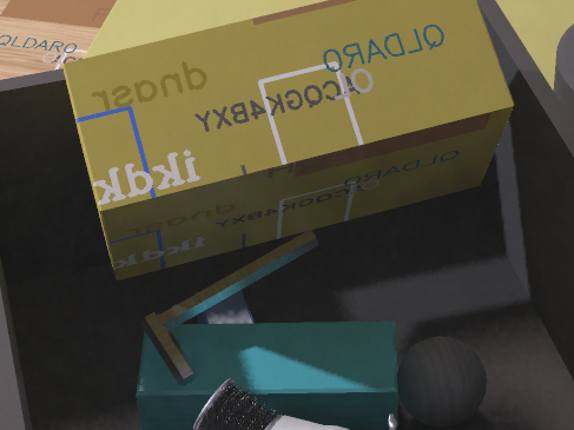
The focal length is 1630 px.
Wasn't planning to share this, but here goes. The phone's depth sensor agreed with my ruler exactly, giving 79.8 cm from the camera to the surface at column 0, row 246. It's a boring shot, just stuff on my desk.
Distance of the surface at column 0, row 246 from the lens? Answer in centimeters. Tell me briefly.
79.8 cm from the camera.
